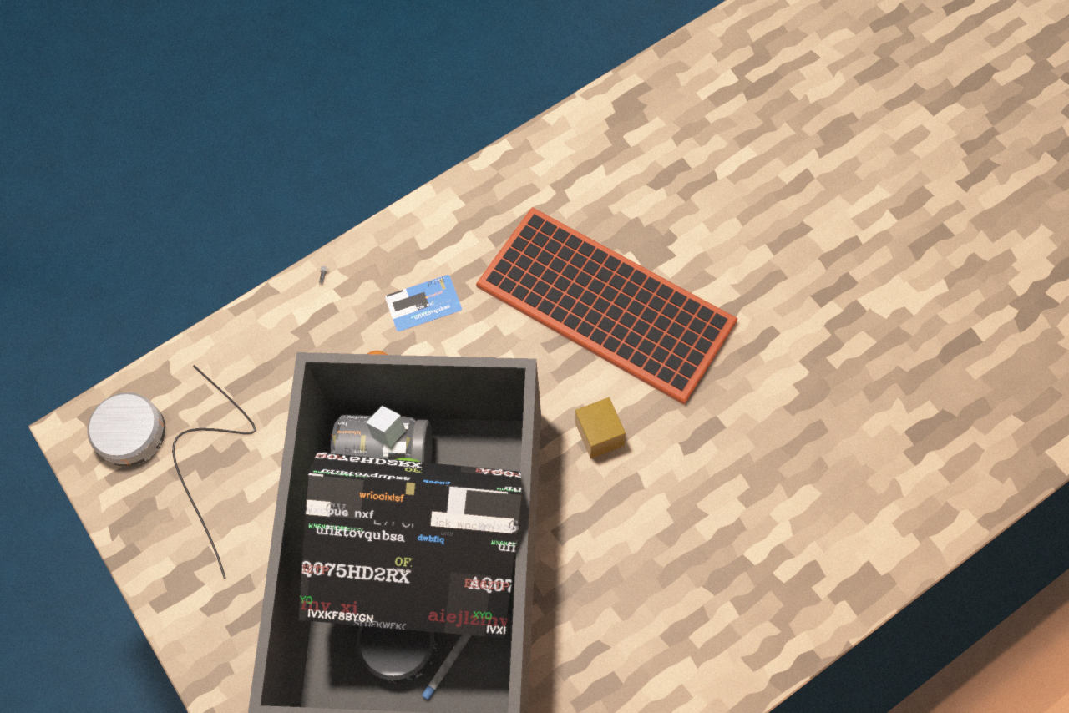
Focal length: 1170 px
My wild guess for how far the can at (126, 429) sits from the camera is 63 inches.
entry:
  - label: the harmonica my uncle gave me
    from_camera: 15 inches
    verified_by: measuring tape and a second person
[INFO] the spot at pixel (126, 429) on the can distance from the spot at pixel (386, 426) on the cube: 13.1 inches
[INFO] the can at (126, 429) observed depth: 54.6 inches
